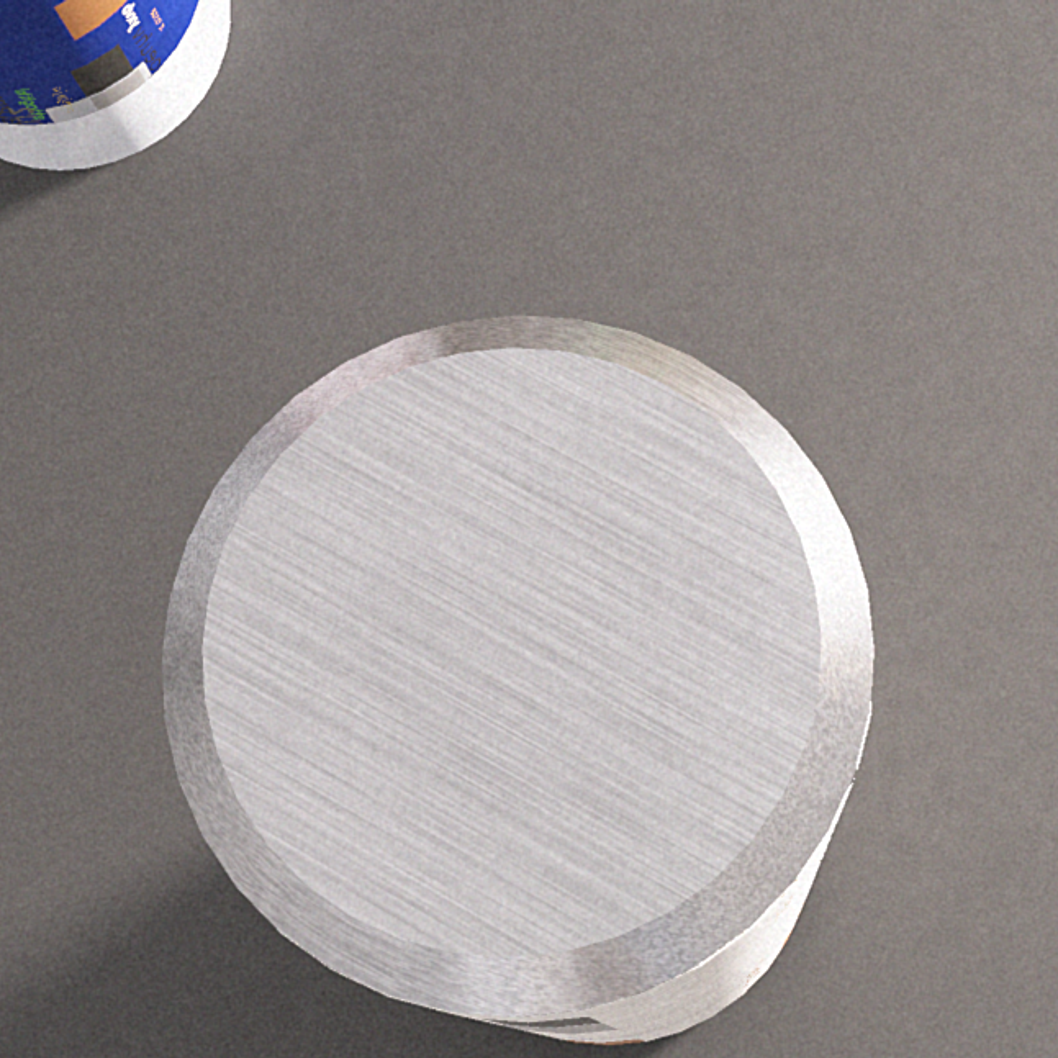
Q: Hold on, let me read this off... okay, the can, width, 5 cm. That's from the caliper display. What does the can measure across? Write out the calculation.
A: True size ≈ 5.0 cm, as given
No estimate is needed, so the answer is 5.0 cm.
